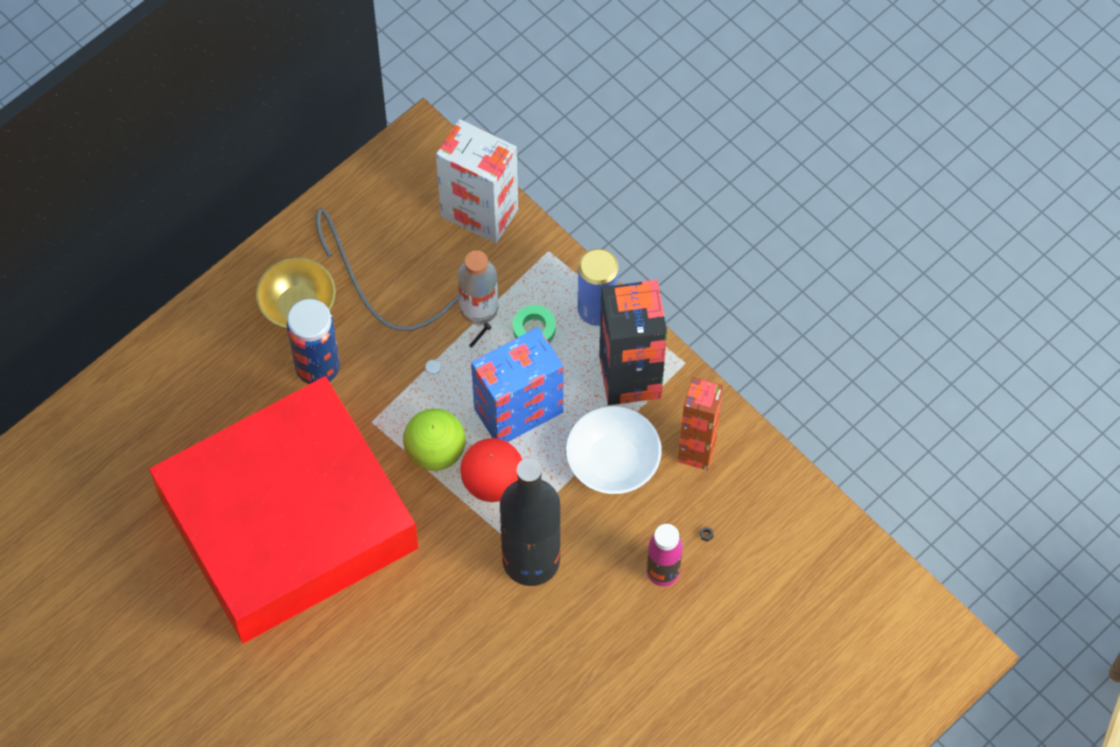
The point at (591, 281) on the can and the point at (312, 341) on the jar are 1.2 feet apart.
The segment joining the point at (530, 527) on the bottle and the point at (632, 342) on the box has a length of 0.9 feet.
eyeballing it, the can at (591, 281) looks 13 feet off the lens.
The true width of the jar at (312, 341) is 0.2 feet.
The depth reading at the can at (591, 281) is 12 feet.
